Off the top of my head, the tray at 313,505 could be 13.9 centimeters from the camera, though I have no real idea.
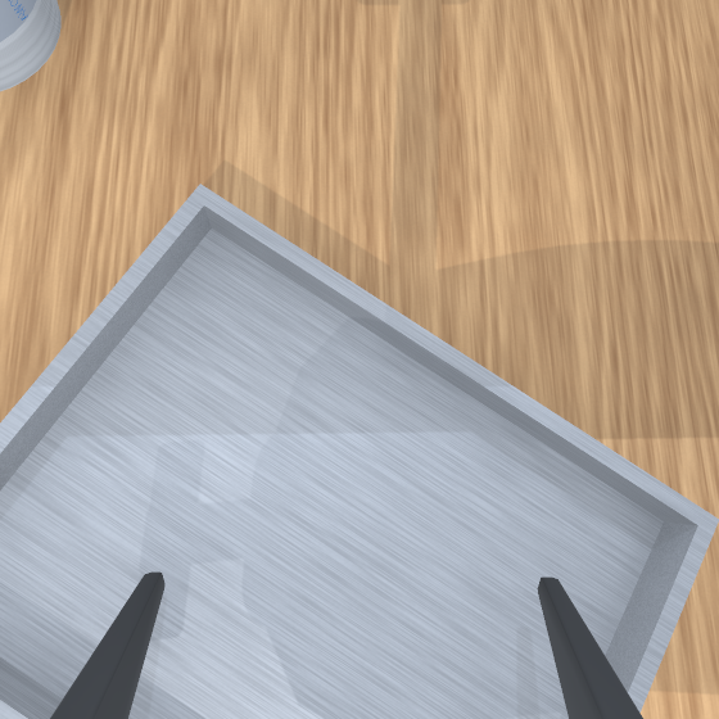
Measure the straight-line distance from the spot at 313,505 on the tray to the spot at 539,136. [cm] Just about 14.6 centimeters.
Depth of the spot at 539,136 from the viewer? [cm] The camera is 18.6 centimeters from the spot at 539,136.
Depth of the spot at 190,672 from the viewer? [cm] Its depth is about 13.4 centimeters.
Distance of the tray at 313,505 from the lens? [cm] I'd estimate 14.7 centimeters.
